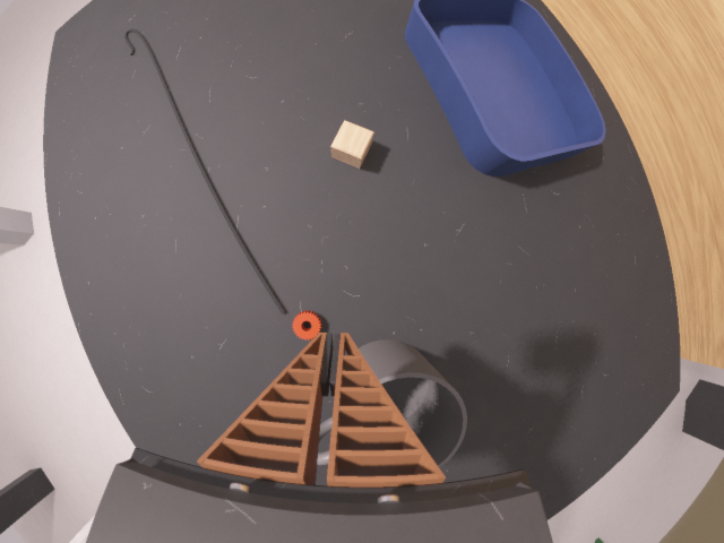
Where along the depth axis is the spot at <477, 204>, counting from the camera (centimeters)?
26.5
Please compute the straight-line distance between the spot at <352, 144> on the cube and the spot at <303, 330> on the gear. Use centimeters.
15.8
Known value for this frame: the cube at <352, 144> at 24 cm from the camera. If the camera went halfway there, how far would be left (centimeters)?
12
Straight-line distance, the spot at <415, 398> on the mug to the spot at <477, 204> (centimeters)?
20
